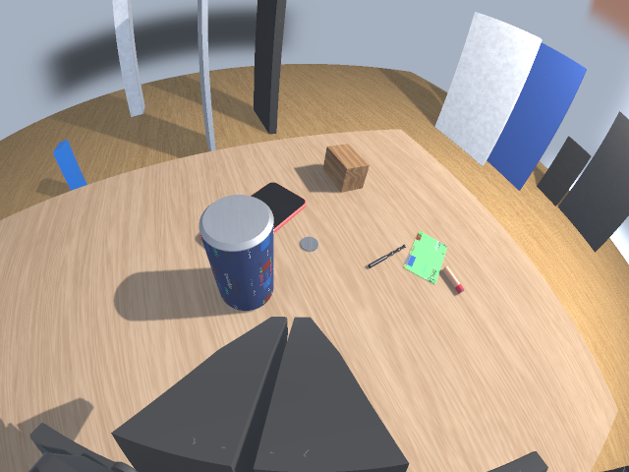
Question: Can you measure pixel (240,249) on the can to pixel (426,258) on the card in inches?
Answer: Roughly 11.2 inches.

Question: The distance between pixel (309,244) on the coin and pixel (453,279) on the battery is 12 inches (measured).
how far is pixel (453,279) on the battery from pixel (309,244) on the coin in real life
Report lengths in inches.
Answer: You said it's 12 inches.

